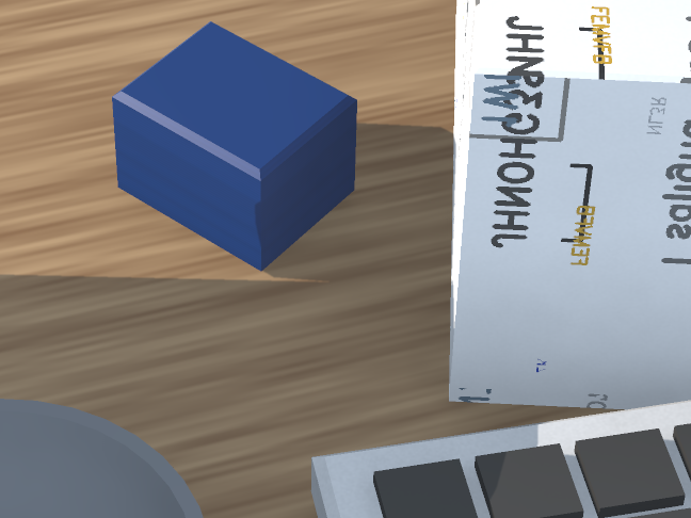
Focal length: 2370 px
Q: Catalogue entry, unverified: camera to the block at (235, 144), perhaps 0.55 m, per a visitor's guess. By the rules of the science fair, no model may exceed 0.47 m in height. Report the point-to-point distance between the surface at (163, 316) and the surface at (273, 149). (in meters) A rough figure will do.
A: 0.04
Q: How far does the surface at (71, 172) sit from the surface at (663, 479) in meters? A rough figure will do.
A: 0.15
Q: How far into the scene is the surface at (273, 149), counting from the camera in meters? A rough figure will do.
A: 0.47
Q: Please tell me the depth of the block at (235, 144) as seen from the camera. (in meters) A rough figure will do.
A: 0.47
